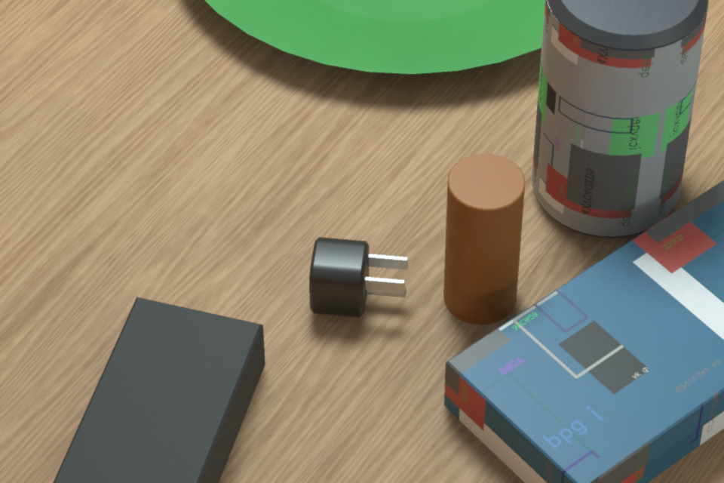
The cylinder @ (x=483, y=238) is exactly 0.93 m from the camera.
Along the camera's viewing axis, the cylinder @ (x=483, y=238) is 0.93 m out.
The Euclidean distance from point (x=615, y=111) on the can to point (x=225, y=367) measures 0.19 m.
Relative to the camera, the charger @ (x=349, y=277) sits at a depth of 0.95 m.
